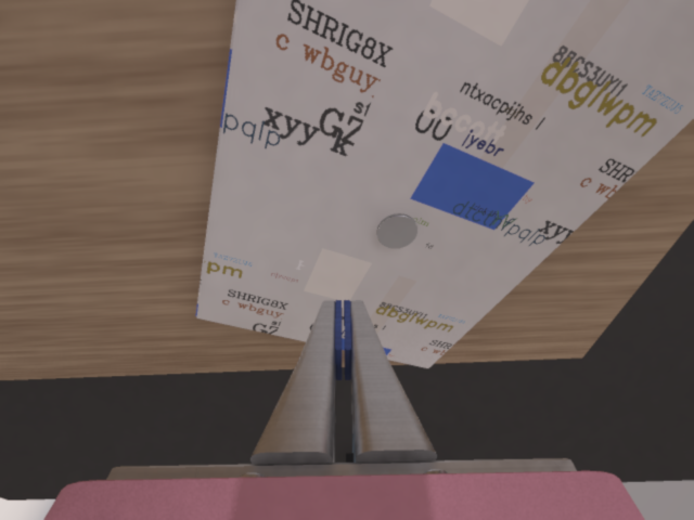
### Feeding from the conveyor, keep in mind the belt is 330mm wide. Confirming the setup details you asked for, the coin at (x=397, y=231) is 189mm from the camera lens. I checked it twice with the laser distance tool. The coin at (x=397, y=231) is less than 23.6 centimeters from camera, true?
yes

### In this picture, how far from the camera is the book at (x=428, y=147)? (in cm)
15.9

